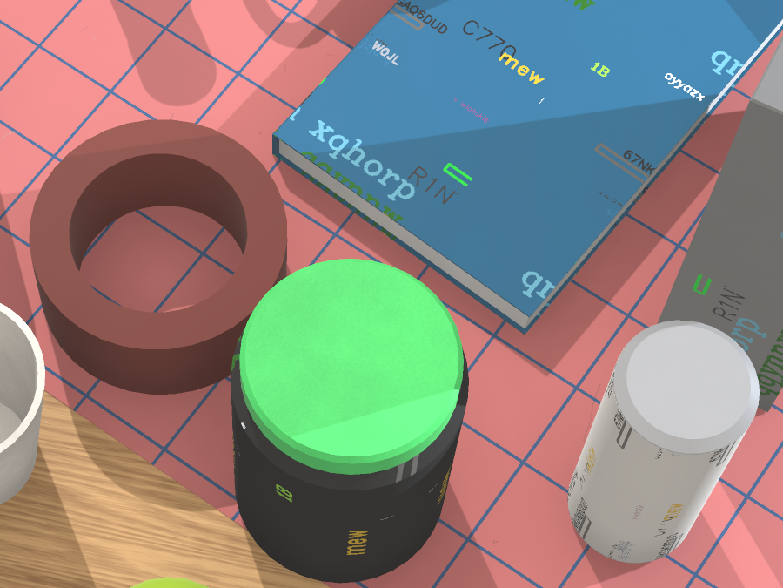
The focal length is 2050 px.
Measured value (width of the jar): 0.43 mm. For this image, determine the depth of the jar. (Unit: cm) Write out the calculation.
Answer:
0.43 mm can't be right, so I'll go by the picture.
Actual size ≈ 8.5 cm
Edge pixels: (232, 420), (462, 420)
Size in pixels = 462 - 232 = 230 px
Distance from the camera = focal length · actual size / size in pixels = 2050 · 8.5 / 230 = 75.8 cm
